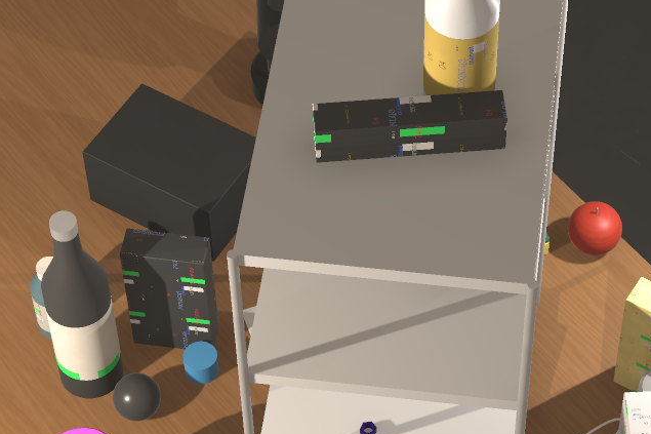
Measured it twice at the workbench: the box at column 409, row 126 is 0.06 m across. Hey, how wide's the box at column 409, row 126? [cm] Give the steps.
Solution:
Actual size = 6.0 cm (given)
Answer: 6.0 cm
